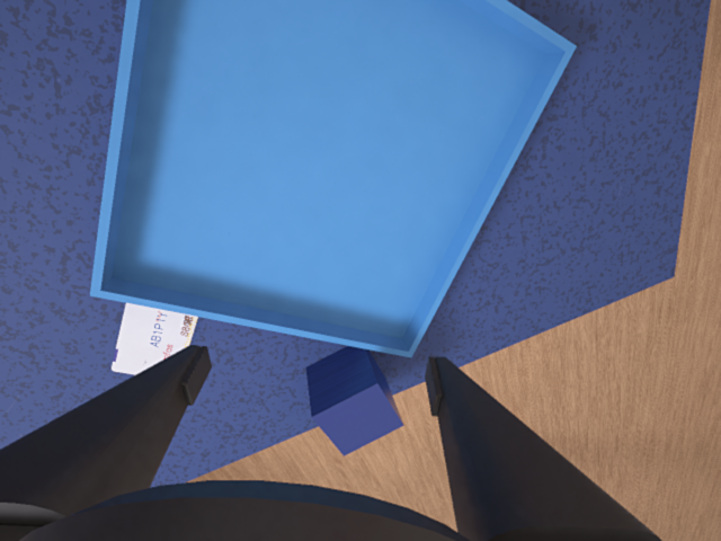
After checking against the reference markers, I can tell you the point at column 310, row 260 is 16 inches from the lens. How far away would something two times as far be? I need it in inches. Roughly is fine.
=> 32
